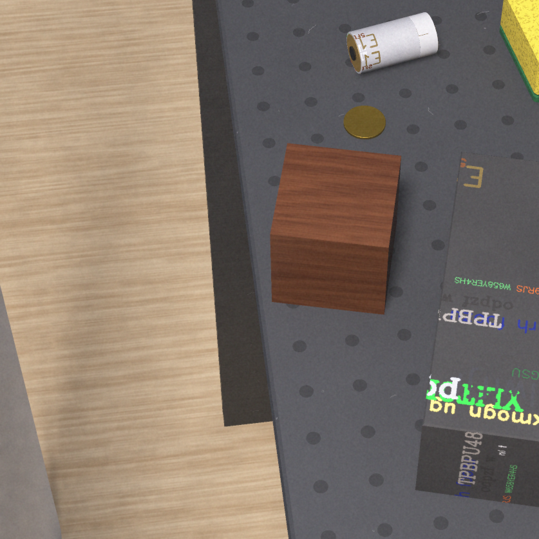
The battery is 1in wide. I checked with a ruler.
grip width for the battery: 1in.
